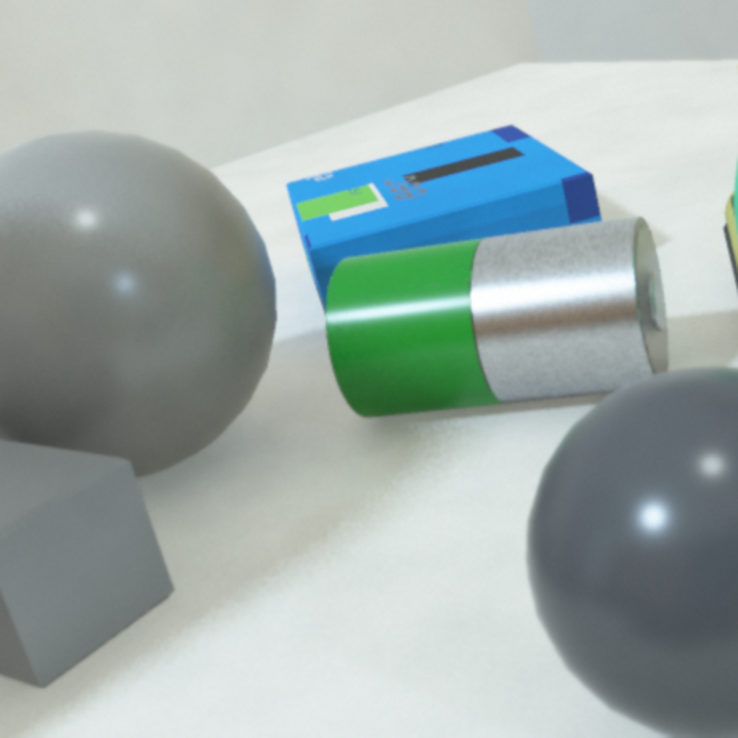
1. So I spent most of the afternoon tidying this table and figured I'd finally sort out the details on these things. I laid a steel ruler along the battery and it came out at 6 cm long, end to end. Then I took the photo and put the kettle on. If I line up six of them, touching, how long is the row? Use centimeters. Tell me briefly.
That comes to 36cm.
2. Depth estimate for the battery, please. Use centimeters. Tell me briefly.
The camera is 22cm from the battery.
